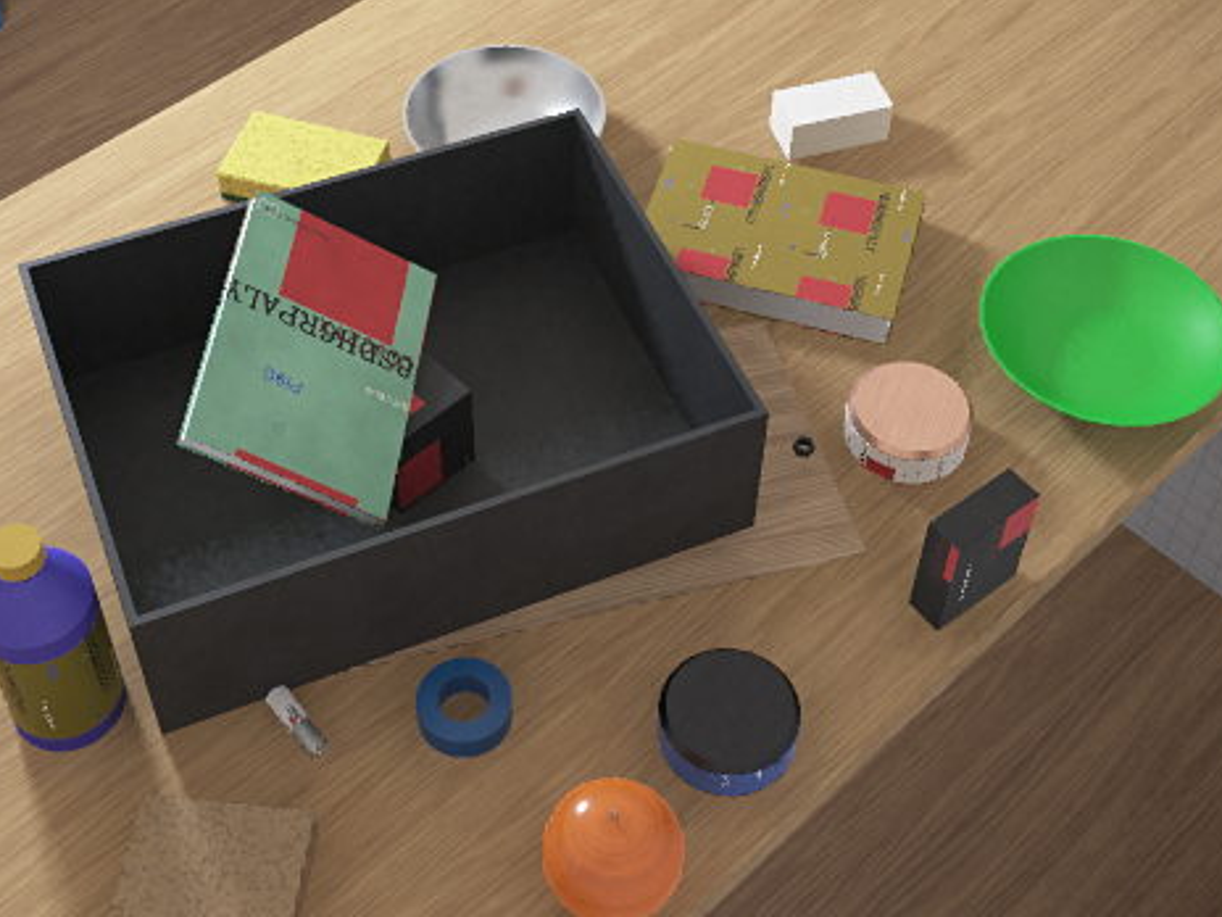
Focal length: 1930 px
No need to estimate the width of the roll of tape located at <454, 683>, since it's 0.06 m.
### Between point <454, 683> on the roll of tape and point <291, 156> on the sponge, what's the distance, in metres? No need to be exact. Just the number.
0.49

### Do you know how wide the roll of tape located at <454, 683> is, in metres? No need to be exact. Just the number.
0.06

